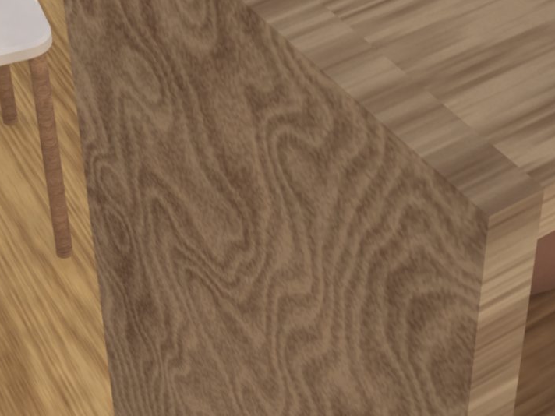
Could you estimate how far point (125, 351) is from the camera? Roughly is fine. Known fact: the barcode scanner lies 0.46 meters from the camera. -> 0.55 meters
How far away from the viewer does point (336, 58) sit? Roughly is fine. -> 0.35 meters
